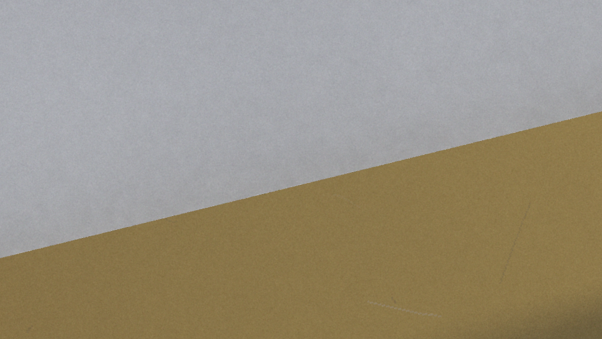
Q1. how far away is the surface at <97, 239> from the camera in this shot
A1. 41.9 inches.

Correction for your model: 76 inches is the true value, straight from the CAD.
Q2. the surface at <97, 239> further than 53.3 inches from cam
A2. Yes.

